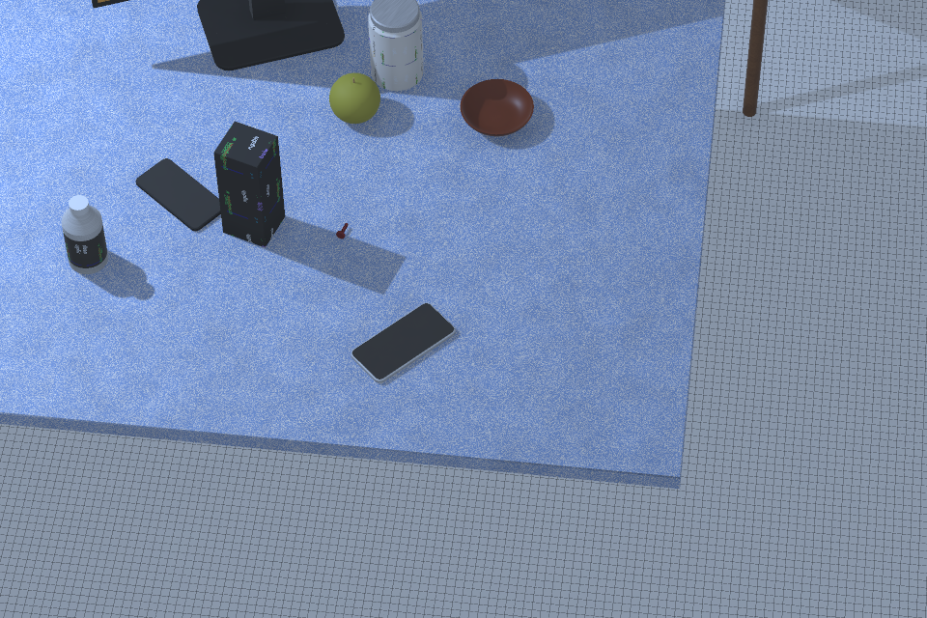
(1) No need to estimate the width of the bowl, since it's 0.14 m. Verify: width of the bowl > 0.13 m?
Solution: yes
